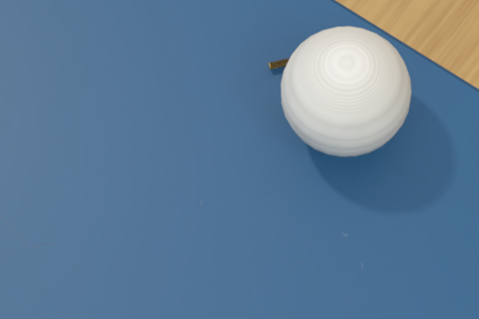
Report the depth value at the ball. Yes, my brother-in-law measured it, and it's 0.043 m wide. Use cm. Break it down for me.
Physical size ~ 4.3 cm (your figure)
Opposite edges: (281, 94), (410, 88)
Size in the image = sqrt((410 - 281)**2 + (94 - 88)**2) = 129 px
Focal length ~ 1710 px
Distance = focal length * physical size / size in the image = 1710 * 4.3 / 129 = 57.0 cm
